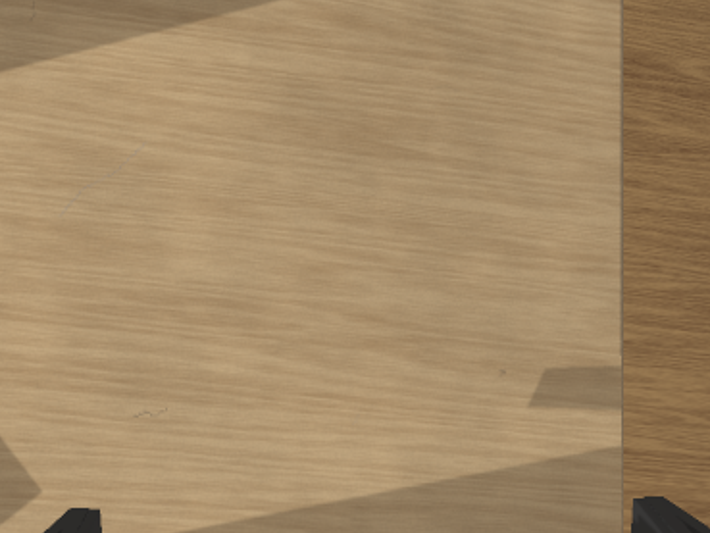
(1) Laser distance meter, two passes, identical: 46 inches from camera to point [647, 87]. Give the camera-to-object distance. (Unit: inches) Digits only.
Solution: 46
